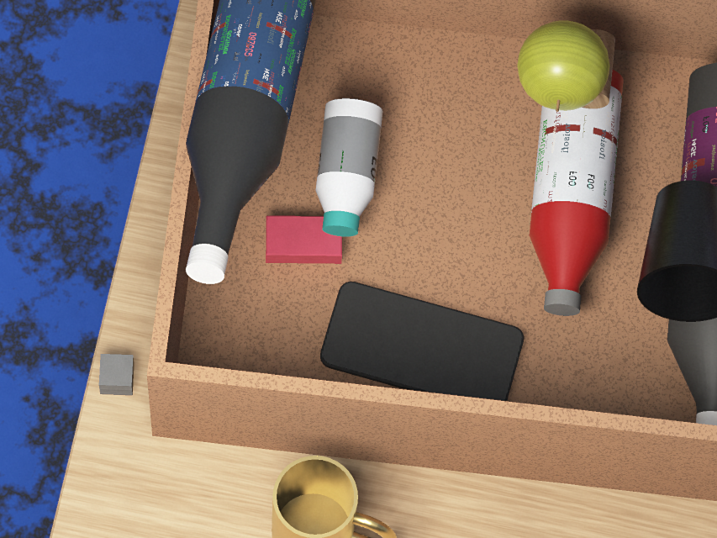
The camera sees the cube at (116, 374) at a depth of 2.84 m.
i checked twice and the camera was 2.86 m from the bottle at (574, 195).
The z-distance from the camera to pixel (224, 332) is 2.88 m.
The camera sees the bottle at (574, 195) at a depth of 2.86 m.
